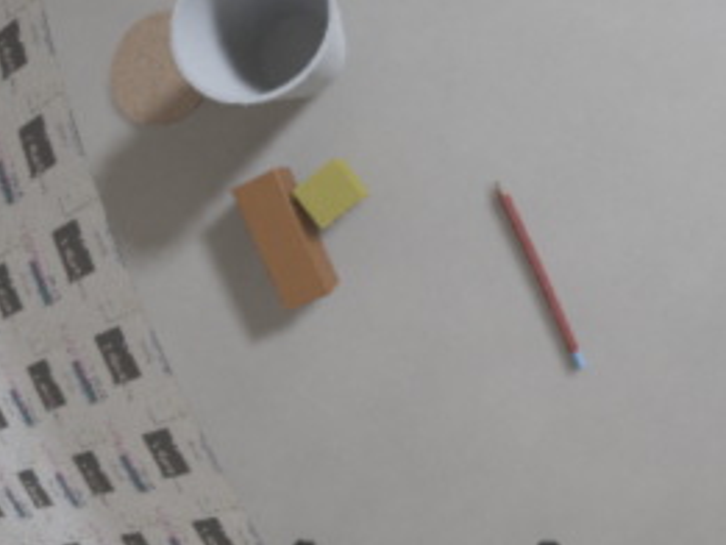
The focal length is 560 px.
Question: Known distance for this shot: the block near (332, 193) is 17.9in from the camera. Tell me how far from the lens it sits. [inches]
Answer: 17.9in

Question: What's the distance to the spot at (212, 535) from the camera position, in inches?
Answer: 65.3in

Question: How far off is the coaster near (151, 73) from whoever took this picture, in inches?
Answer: 19.6in

